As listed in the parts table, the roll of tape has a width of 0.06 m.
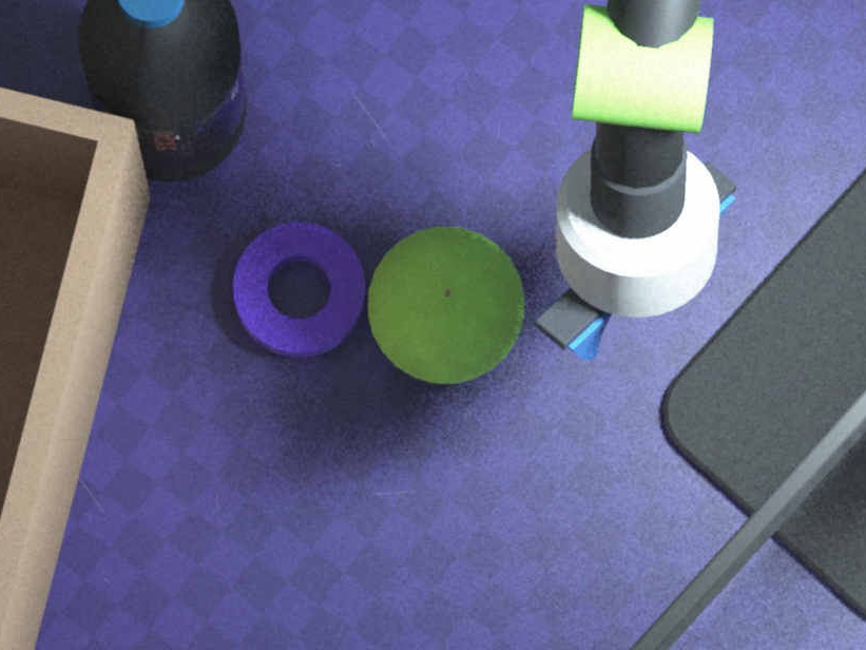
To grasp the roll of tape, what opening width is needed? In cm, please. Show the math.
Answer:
True span = 6.0 cm, as given
There's nothing to calculate: the width is 6.0 cm.
